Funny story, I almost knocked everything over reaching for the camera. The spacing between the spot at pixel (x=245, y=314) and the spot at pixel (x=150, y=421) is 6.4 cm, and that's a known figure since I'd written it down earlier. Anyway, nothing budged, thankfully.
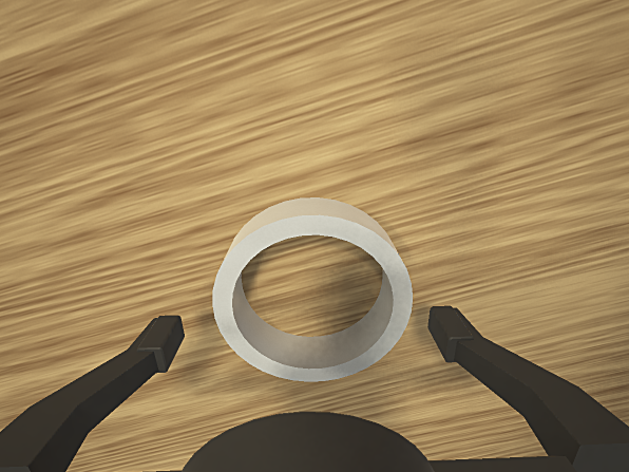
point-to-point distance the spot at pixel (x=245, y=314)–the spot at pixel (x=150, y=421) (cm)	6.4
